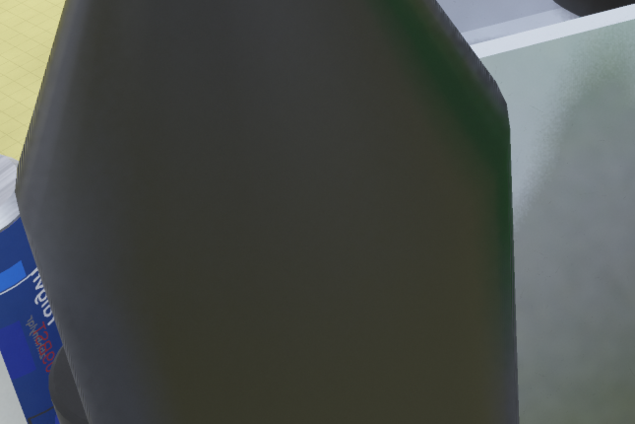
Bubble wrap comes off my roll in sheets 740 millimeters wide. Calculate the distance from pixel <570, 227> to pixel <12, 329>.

about 181 millimeters

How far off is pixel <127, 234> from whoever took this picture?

about 196 millimeters

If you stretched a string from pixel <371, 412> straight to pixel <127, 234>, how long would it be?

about 51 millimeters

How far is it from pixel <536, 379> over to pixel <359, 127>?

about 266 millimeters

